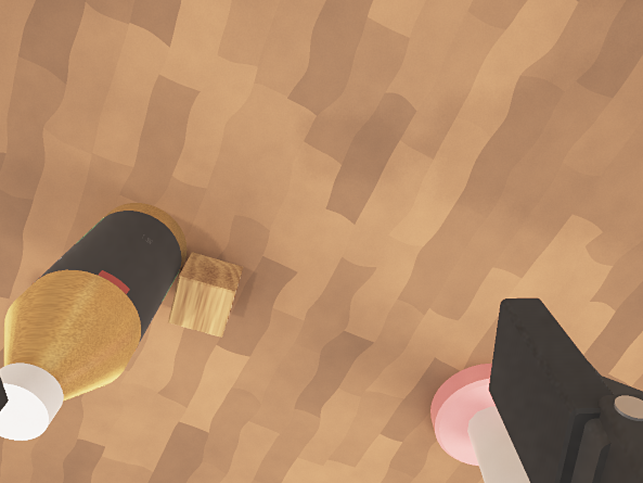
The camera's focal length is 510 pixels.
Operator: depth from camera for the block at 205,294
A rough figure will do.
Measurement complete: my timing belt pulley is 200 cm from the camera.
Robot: Its depth is about 33 cm.
